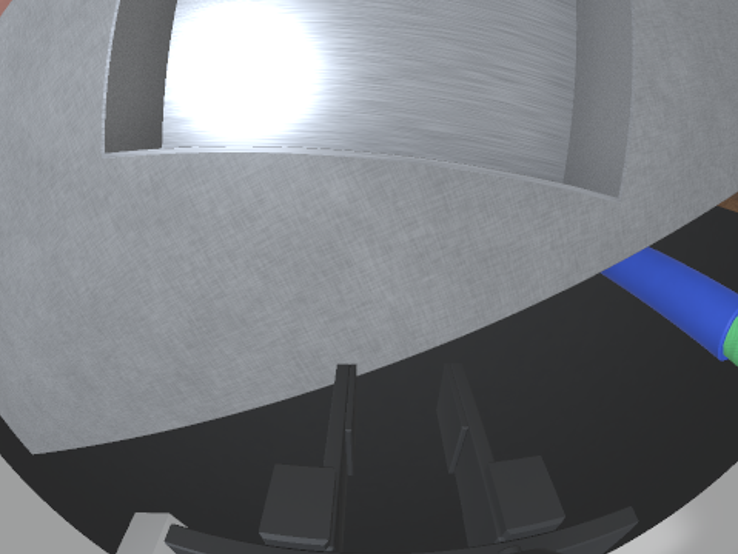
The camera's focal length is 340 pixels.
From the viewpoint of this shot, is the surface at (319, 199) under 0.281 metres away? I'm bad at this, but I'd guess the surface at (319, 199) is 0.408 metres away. Yes
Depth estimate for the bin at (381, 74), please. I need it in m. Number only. 0.186
